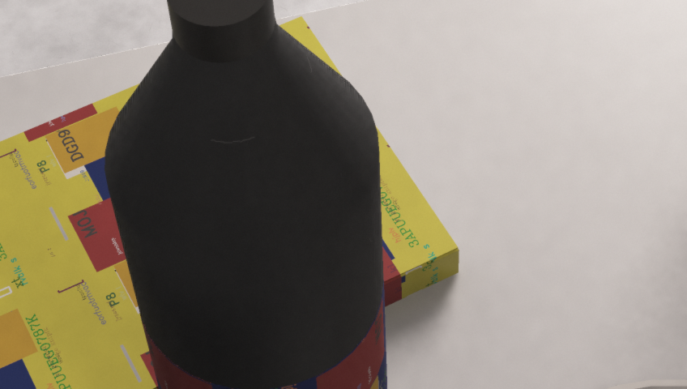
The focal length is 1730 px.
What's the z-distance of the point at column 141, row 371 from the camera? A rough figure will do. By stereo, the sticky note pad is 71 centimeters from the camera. That's 75 centimeters.
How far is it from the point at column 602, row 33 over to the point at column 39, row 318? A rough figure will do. Just about 32 centimeters.
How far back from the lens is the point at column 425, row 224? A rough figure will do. Approximately 79 centimeters.
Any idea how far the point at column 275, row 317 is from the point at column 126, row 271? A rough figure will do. Around 24 centimeters, point to point.
